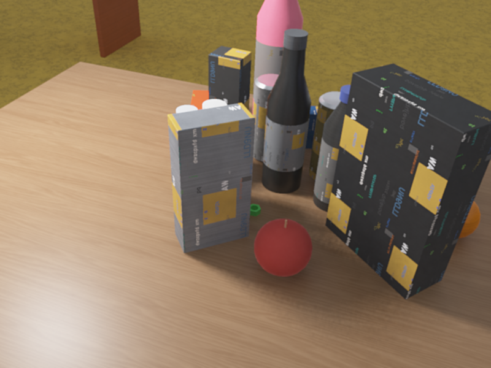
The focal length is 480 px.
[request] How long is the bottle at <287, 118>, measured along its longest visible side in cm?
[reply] My estimate is 23.4 cm.
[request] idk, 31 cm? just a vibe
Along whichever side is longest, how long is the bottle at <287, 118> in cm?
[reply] around 23.4 cm
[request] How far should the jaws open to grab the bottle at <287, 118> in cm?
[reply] 5.7 cm, roughly.
